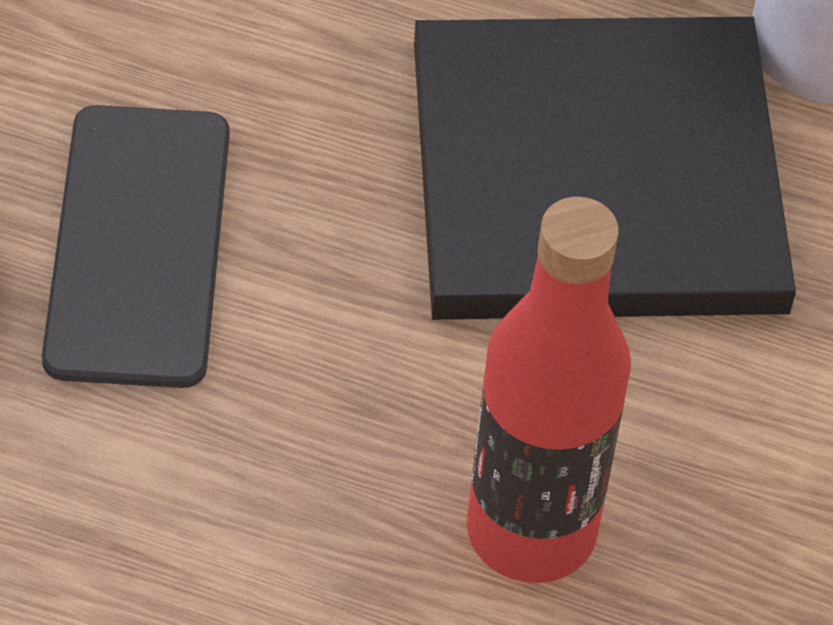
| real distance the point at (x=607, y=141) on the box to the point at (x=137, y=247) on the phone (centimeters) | 23.6 |
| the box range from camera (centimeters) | 142.3 |
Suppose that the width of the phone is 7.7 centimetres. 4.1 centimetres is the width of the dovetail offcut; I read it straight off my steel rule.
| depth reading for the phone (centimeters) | 138.9 |
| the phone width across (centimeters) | 7.7 |
